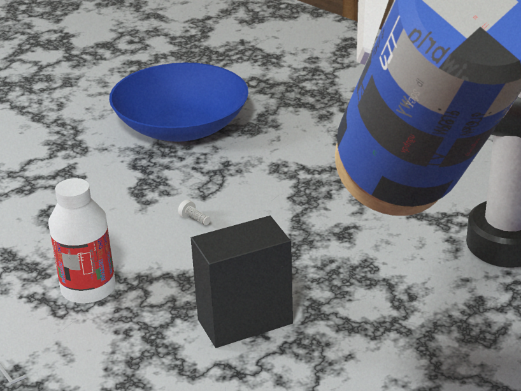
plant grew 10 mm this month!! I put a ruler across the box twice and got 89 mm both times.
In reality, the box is 89 mm wide.
